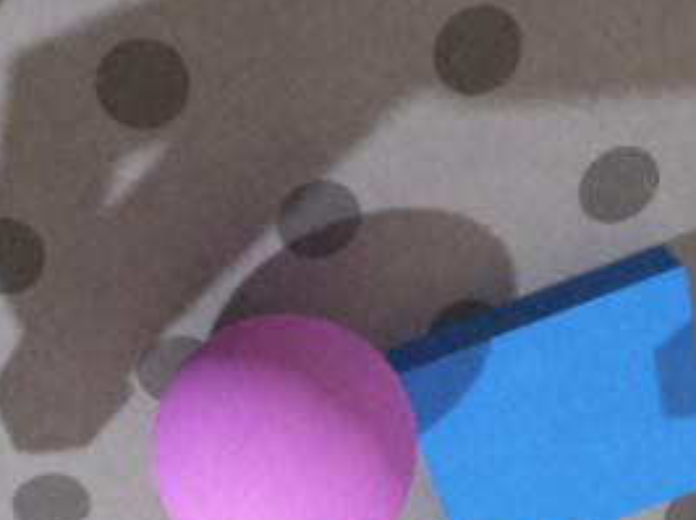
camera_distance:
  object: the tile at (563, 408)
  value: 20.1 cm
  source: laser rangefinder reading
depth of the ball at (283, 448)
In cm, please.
15.4 cm
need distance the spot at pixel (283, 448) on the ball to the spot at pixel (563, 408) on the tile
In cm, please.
6.7 cm
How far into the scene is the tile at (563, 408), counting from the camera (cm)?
20.1 cm
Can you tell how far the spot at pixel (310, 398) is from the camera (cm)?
15.7 cm
